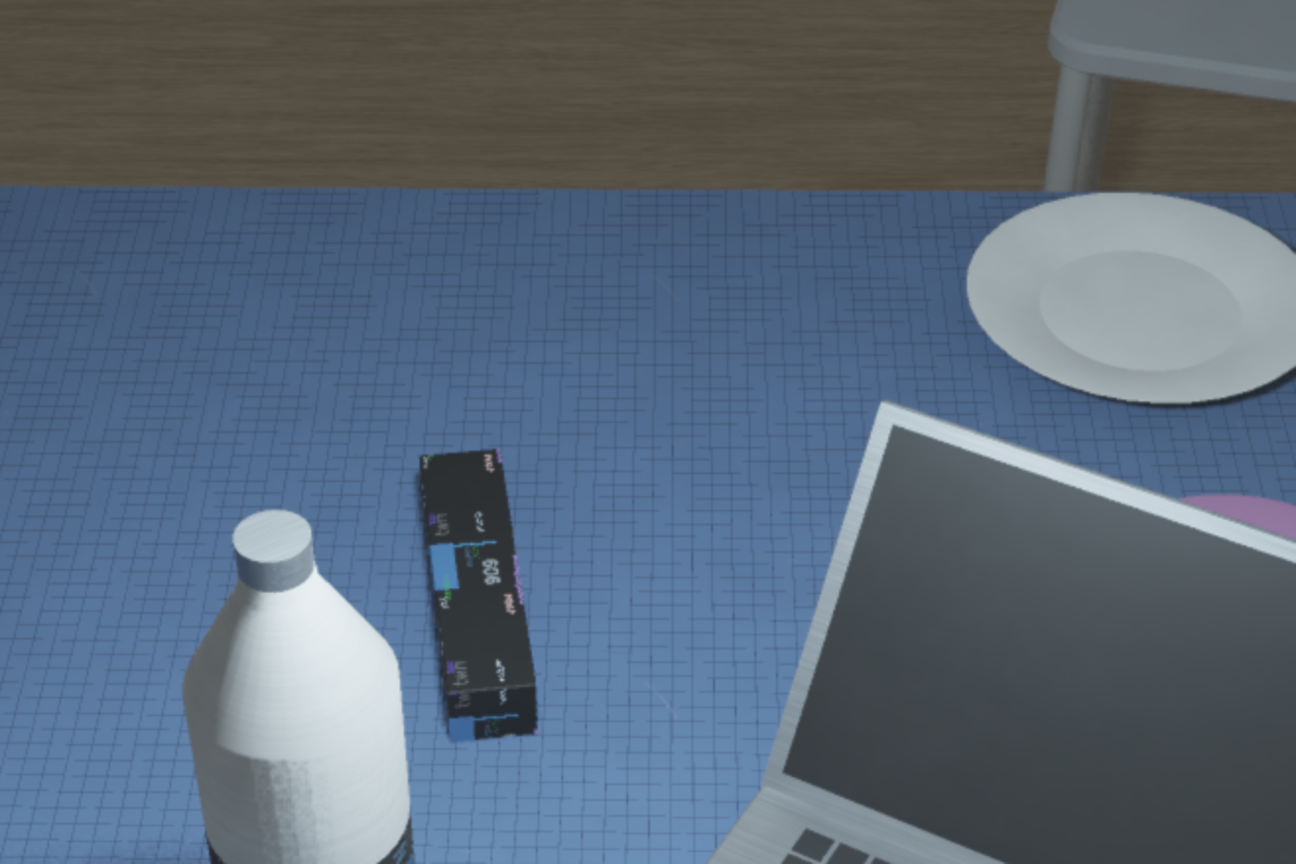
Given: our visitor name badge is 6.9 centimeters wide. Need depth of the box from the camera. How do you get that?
Real size ≈ 4.7 cm
Opposite edges: (433, 600), (521, 589)
Size in pixels = sqrt((521 - 433)^2 + (600 - 589)^2) = 89 px
Focal length ≈ 2550 px
Depth = focal length * real size / size in pixels = 2550 * 4.7 / 89 = 134.7 cm
